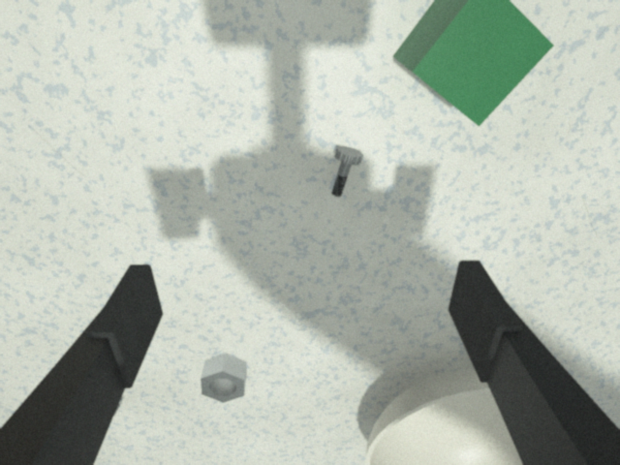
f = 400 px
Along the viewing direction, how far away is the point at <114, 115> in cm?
16.8 cm
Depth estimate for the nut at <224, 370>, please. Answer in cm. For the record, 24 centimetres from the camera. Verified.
24 cm
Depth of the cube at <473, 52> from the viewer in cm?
13.2 cm
